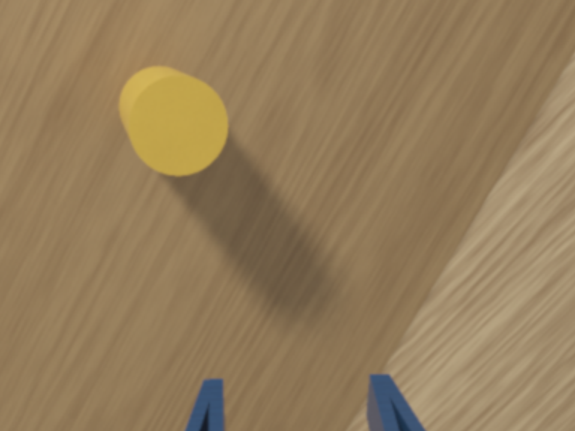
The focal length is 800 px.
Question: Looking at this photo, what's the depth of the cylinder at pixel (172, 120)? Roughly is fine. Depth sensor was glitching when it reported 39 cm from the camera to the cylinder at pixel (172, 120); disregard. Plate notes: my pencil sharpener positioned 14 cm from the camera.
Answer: 23 cm.

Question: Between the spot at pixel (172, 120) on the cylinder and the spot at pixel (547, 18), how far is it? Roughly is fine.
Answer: 17 cm.

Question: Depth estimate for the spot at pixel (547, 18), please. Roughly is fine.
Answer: 32 cm.

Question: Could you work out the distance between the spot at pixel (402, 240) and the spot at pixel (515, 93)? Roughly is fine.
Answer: 7 cm.

